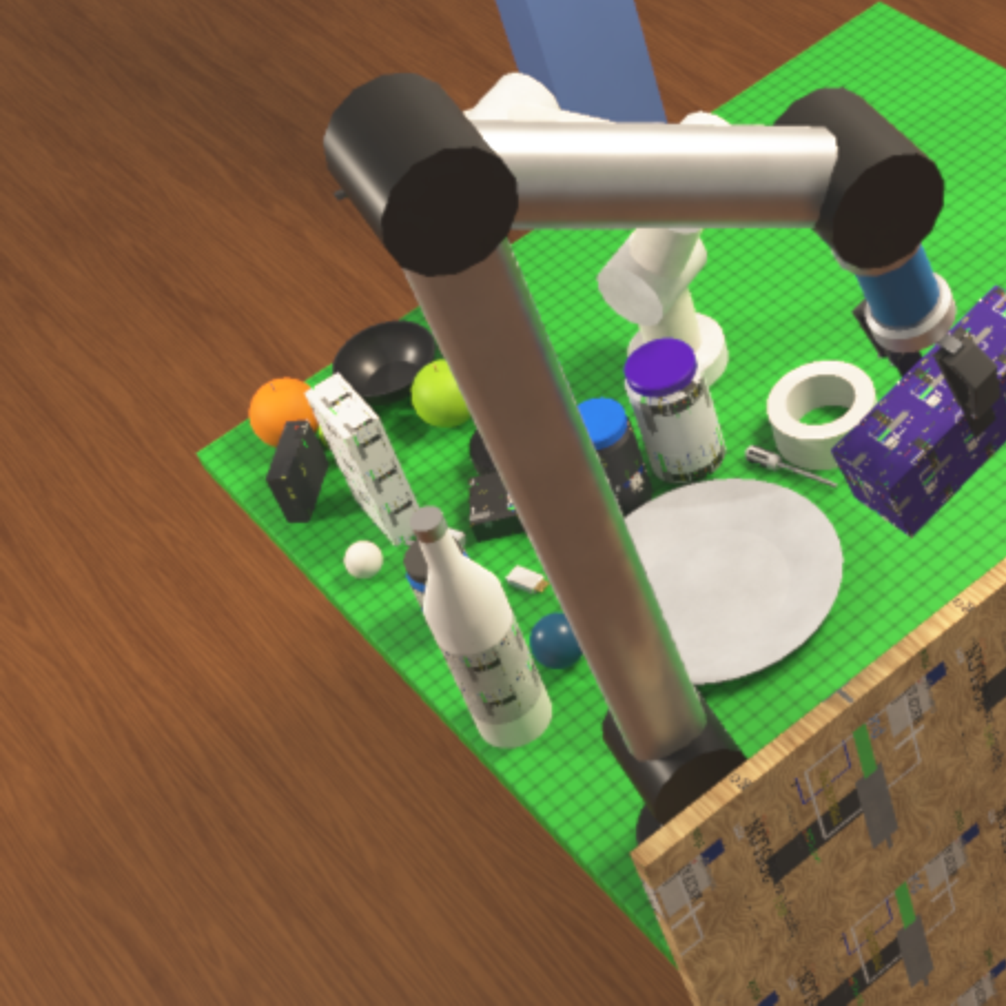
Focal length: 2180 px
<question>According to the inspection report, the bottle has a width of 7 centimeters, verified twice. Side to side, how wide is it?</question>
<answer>7 centimeters.</answer>
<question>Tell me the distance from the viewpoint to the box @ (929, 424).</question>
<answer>173 centimeters.</answer>
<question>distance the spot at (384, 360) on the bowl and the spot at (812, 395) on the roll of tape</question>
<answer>52 centimeters.</answer>
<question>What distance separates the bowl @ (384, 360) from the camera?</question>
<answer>250 centimeters.</answer>
